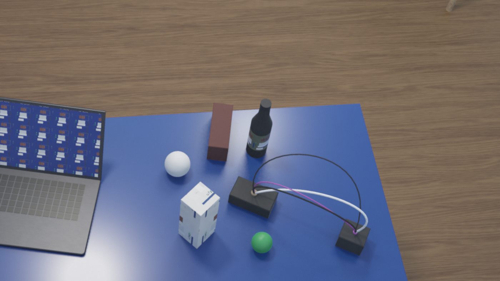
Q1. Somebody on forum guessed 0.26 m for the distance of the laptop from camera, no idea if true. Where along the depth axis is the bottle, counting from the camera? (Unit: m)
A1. ~2.18 m

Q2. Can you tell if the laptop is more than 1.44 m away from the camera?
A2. Yes

